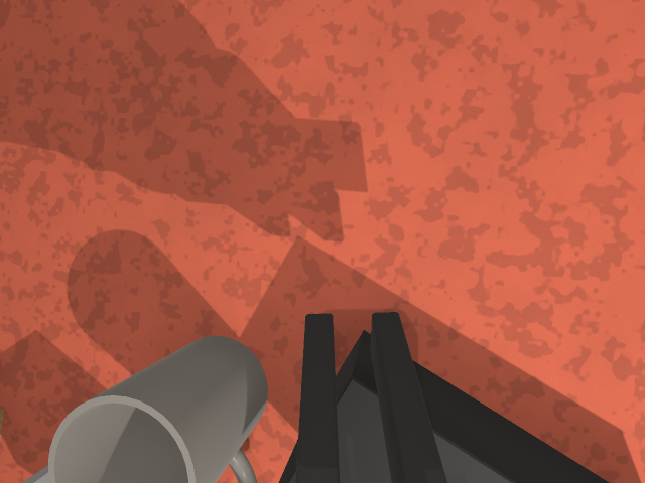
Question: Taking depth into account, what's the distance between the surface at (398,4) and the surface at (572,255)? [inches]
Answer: ~6.7 in

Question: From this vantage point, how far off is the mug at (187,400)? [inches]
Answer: ~6.6 in

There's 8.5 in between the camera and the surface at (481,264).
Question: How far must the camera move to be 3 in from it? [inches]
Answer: 5.5 in

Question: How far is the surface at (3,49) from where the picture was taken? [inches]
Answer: ~10.5 in

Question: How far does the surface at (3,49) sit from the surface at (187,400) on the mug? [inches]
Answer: ~10.9 in

